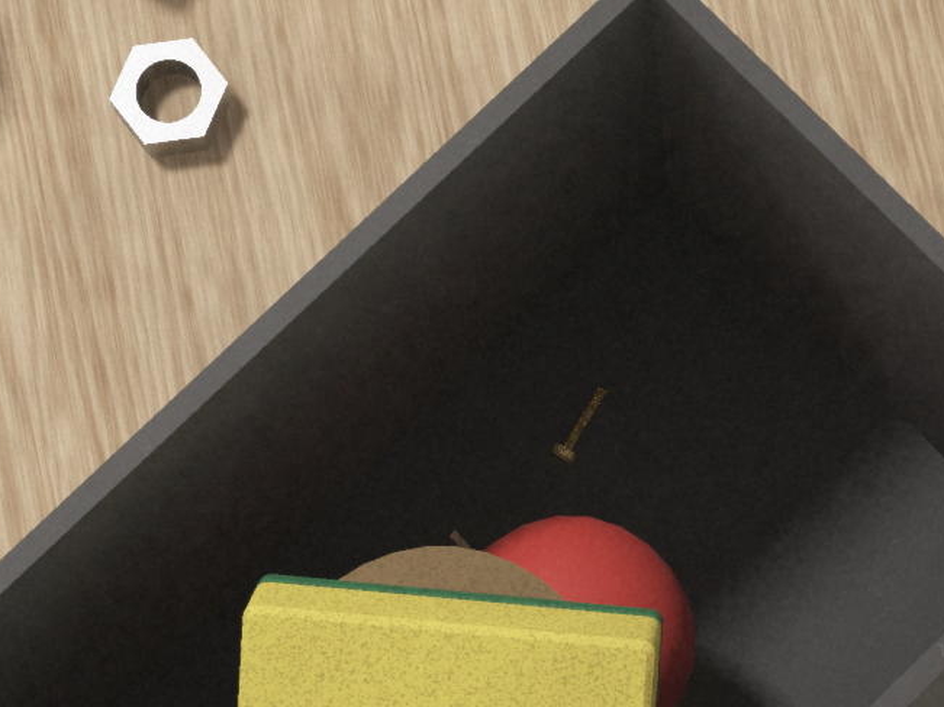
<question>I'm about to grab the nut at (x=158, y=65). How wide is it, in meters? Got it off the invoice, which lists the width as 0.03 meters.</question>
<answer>0.03 meters</answer>
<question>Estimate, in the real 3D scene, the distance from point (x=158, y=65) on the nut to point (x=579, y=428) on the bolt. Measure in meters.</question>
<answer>Roughly 0.16 meters</answer>
